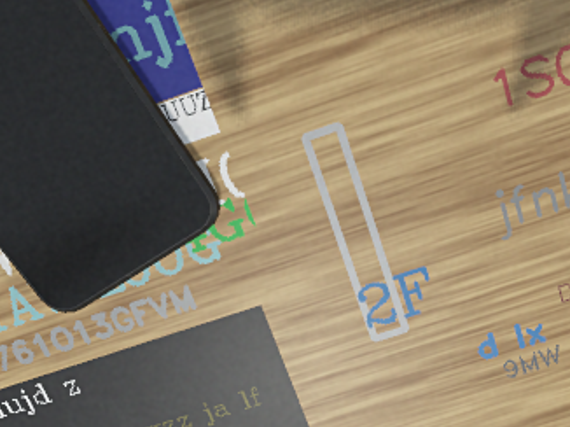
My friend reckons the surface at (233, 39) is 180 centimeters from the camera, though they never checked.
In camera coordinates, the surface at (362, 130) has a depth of 19.6 centimeters.
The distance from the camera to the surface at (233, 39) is 19.6 centimeters.
